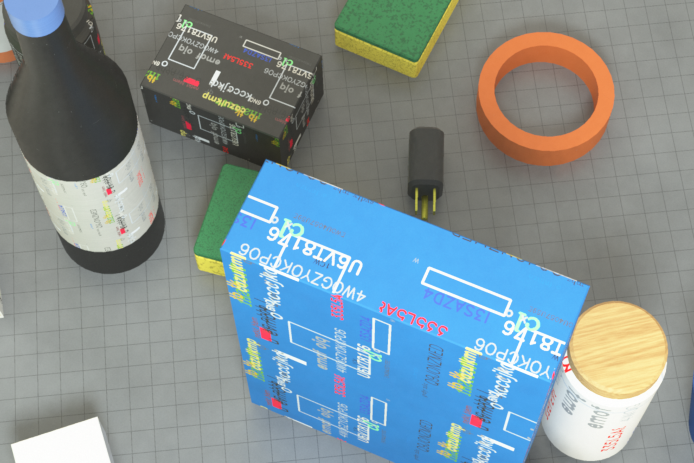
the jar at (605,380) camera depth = 35.9 inches.
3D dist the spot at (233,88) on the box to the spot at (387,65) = 5.2 inches.
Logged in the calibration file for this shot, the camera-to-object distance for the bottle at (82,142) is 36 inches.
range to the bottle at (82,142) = 36 inches.
